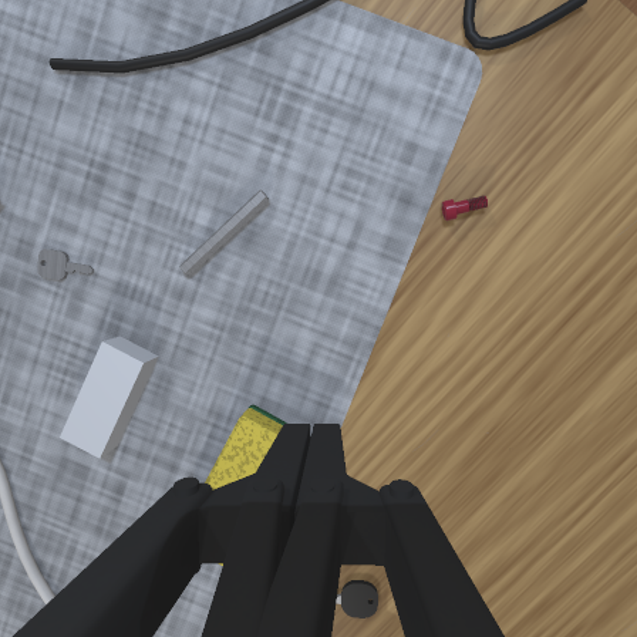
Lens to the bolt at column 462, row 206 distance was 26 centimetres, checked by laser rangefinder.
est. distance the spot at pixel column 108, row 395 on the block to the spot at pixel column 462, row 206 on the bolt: 27 centimetres
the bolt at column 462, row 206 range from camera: 26 centimetres
